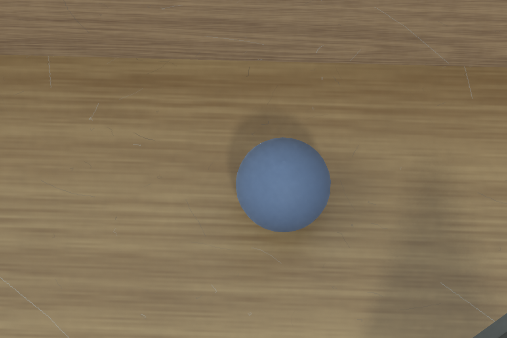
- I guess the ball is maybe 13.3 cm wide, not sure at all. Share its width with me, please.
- 6.5 cm
